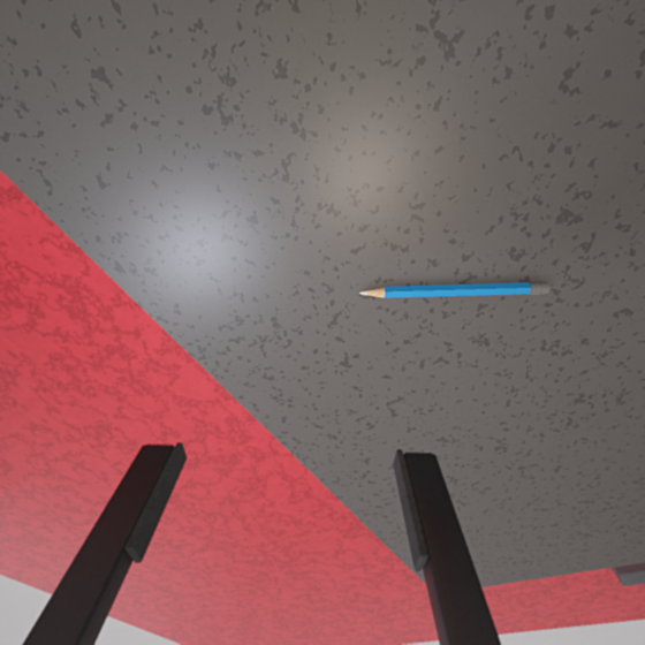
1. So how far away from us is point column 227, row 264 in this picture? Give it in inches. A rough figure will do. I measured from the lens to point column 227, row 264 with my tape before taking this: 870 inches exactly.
Roughly 9 inches. The 870 inches figure must have the wrong number or unit.
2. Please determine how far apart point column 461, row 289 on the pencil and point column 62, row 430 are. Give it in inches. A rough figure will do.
85 inches.
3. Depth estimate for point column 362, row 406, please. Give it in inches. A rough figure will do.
12 inches.
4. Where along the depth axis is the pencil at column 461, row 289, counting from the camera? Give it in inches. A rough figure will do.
9 inches.
